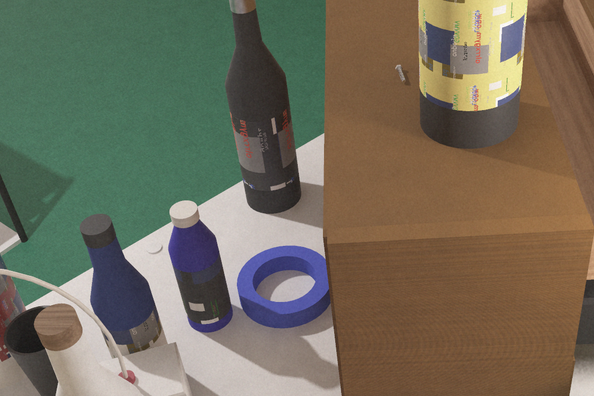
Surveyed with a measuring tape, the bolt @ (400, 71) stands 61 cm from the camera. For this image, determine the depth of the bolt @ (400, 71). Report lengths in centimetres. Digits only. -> 61
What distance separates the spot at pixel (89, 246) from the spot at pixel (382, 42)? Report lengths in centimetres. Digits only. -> 27.3
